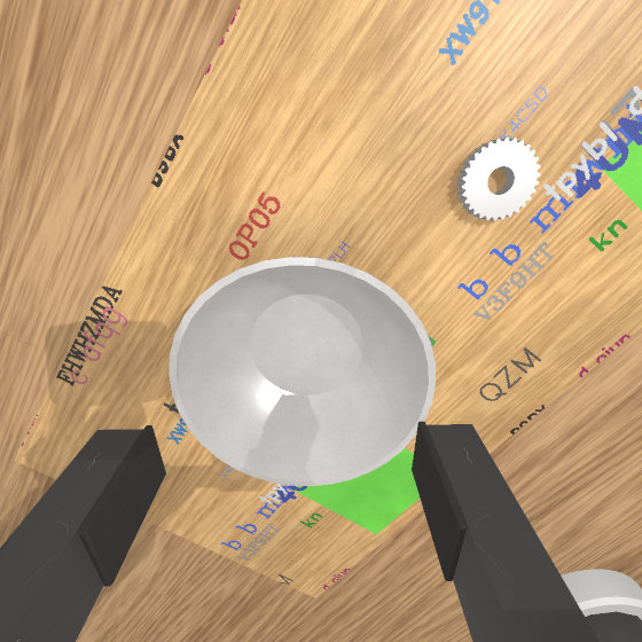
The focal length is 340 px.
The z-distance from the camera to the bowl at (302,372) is 18.5 cm.
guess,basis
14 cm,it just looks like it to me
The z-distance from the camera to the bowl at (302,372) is 18.5 cm.
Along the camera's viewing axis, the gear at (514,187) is 14.5 cm out.
